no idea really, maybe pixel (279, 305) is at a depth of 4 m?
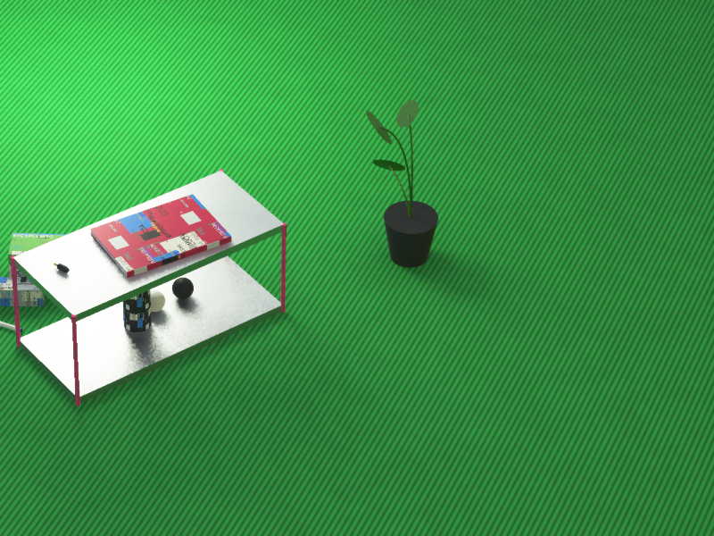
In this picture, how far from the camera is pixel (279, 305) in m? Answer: 5.33 m.
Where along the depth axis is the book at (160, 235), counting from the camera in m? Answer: 5.15 m.
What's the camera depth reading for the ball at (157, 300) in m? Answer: 5.27 m.
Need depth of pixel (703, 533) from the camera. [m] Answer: 4.88 m.
